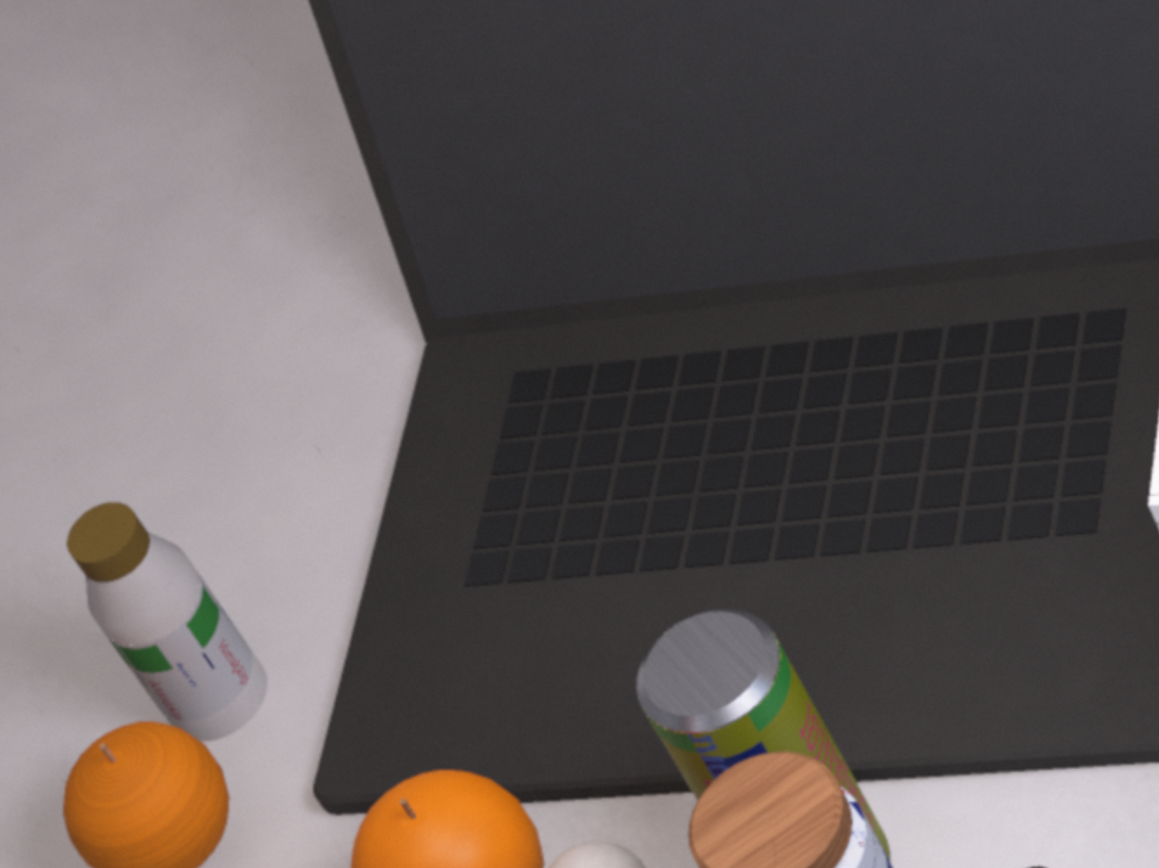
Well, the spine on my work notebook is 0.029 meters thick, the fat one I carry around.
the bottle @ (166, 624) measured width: 0.04 meters
